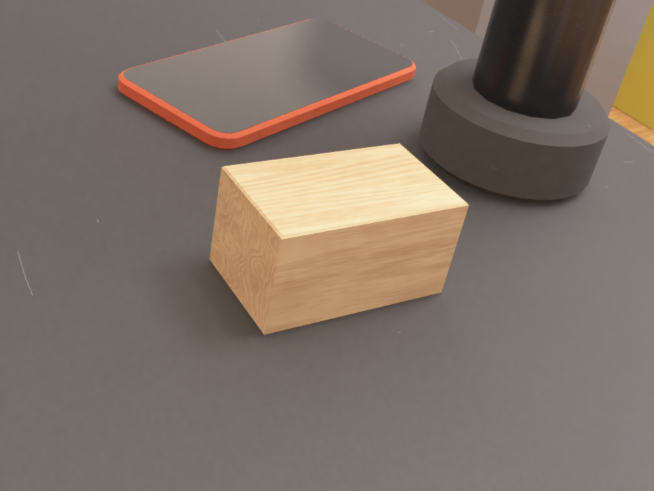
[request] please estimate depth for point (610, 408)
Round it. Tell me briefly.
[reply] Close to 12 in.
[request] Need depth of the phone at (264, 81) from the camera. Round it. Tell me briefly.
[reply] About 17 in from the camera.
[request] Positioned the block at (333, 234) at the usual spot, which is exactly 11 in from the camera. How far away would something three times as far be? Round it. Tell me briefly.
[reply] It works out to 33 in.
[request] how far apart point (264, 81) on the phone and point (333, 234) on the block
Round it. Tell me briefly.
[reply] I get 7 in.
